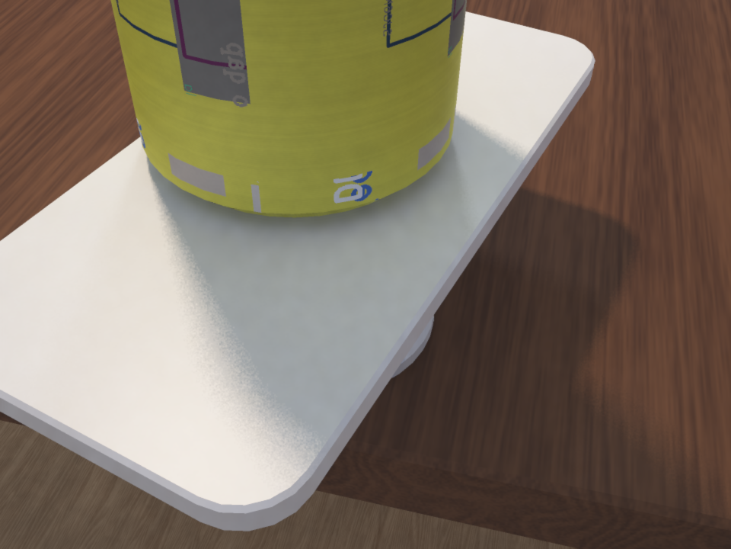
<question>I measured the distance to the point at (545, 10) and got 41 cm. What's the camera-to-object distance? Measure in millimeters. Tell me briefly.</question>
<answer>It's 410 mm.</answer>
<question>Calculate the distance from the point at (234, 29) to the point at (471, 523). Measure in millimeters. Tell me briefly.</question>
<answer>151 mm</answer>
